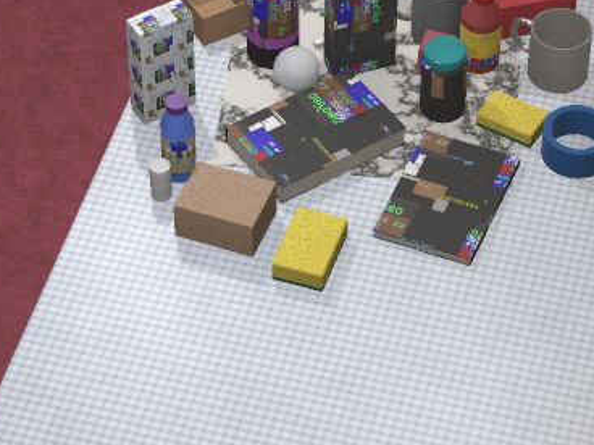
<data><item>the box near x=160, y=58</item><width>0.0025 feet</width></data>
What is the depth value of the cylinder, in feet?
Approximately 11.7 feet
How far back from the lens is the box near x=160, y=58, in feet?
Approximately 11.9 feet
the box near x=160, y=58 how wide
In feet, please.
Roughly 0.3 feet. The 0.0025 feet figure must have the wrong number or unit.
